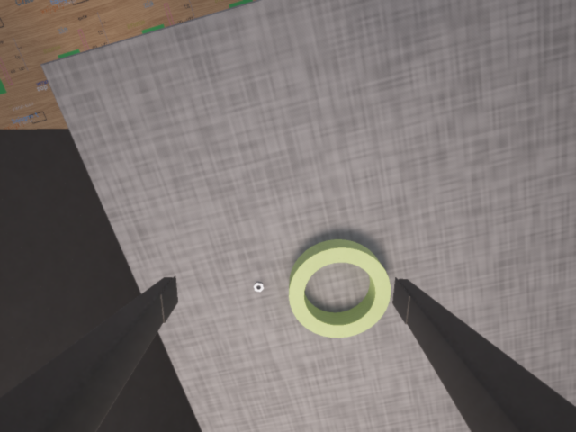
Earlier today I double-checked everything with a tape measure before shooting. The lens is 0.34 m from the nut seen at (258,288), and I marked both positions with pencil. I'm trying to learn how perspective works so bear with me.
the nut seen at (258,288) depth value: 0.34 m
